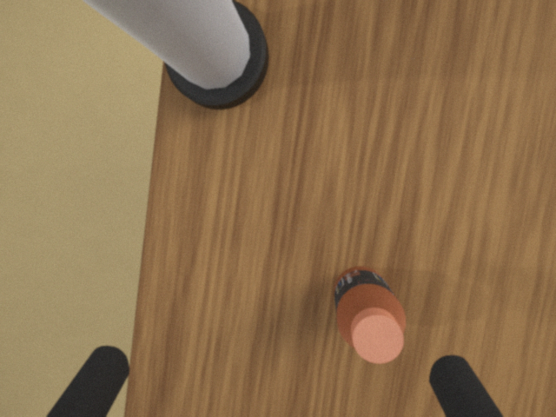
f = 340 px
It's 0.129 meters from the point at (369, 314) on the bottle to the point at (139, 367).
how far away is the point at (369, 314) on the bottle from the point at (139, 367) 0.129 meters
